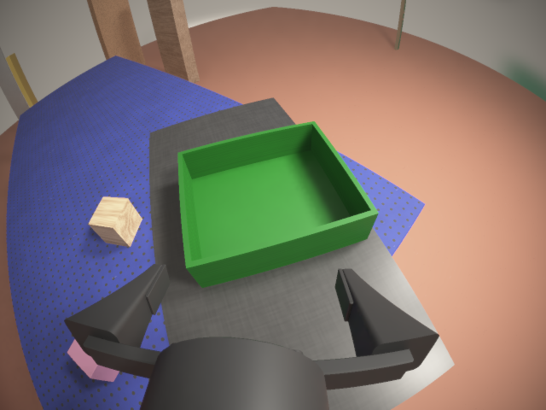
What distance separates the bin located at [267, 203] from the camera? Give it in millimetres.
393 millimeters

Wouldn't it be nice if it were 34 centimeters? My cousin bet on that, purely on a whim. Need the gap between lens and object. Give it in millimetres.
393 millimeters

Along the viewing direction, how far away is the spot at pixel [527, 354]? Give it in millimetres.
590 millimeters

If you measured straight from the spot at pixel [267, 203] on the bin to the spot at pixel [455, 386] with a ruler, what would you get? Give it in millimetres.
957 millimeters

